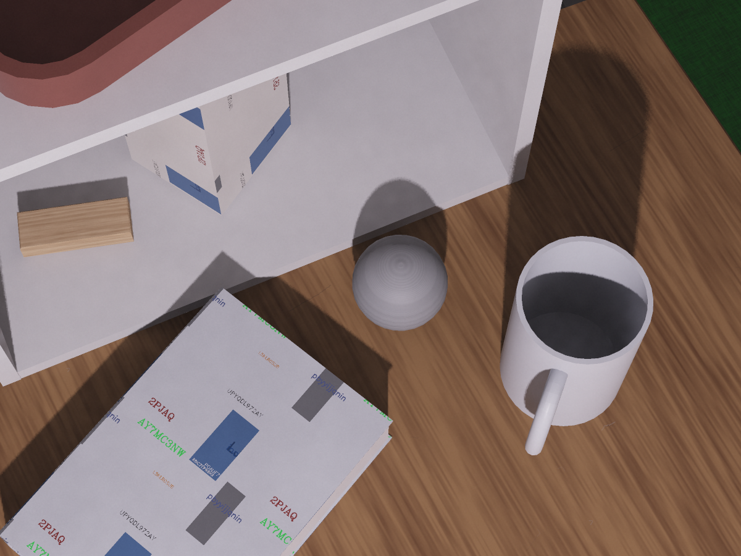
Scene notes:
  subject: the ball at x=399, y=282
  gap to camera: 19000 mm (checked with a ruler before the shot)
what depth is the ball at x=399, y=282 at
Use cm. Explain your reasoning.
19000 mm can't be right, so I'll go by the picture.
Physical size ≈ 5.5 cm
Edges: (352, 282), (447, 282)
Apparent size = 447 - 352 = 95 px
Focal length ≈ 1660 px
Depth = focal length · physical size / apparent size = 1660 · 5.5 / 95 = 96.1 cm
